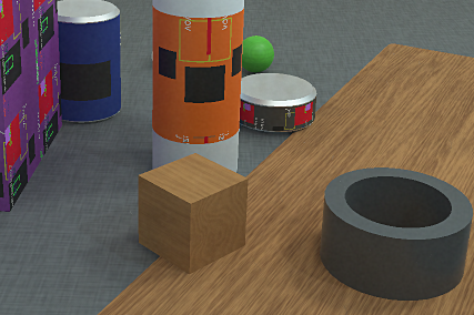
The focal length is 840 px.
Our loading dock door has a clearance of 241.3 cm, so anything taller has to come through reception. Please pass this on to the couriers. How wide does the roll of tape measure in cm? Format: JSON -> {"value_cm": 10}
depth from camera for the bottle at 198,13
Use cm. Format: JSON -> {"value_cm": 66.6}
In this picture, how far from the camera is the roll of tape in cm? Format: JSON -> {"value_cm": 56.2}
